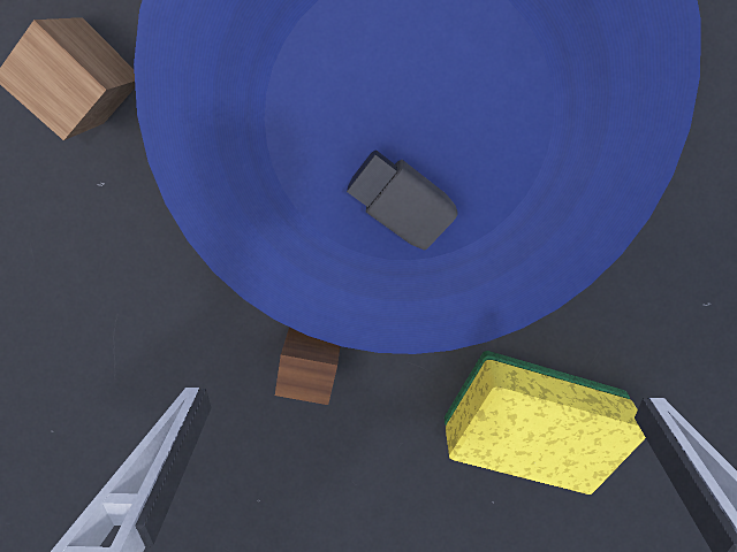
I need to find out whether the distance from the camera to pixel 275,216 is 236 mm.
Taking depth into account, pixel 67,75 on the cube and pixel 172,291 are 107 mm apart.
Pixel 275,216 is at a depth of 199 mm.
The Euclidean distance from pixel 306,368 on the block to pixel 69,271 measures 127 mm.
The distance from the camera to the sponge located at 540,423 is 227 mm.
